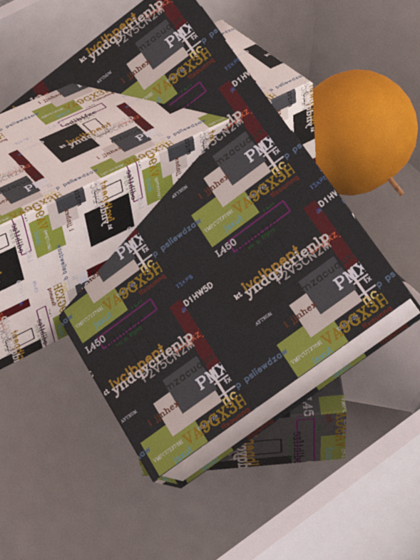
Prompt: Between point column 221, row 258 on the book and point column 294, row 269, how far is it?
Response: 0.032 metres

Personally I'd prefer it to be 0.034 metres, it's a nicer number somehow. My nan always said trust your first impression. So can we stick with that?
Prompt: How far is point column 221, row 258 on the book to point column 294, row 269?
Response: 0.032 metres

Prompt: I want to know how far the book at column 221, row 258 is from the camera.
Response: 0.496 metres

